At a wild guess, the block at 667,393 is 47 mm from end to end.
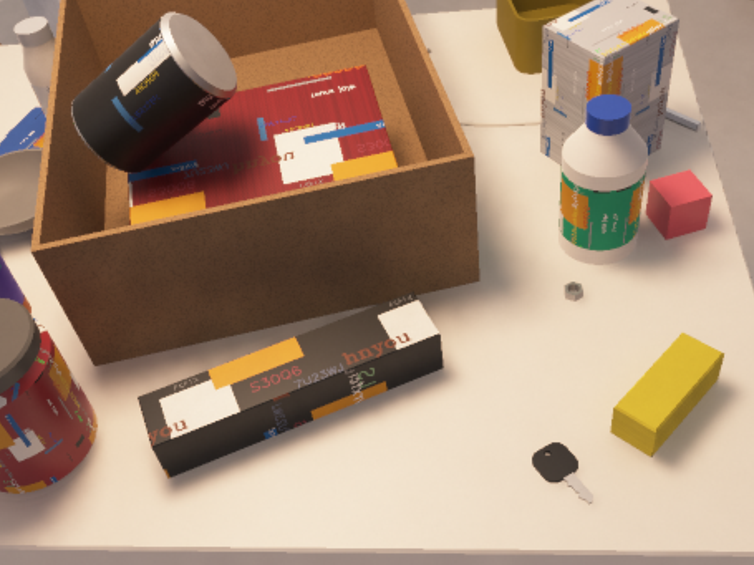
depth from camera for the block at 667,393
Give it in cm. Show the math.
True size ~ 8.5 cm
Endpoints: (624, 441), (707, 344)
Size in pixels = sqrt((707 - 624)**2 + (441 - 344)**2) = 128 px
Focal length ~ 880 px
Distance = focal length * true size / size in pixels = 880 * 8.5 / 128 = 58.4 cm
